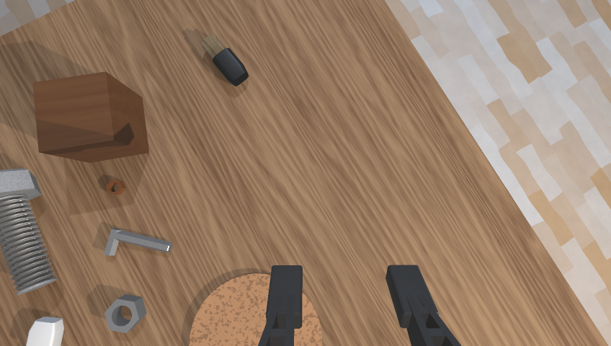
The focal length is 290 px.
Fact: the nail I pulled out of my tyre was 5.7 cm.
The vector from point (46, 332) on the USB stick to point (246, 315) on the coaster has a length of 12.3 cm.
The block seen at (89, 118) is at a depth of 16.8 cm.
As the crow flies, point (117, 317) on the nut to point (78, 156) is 10.7 cm.
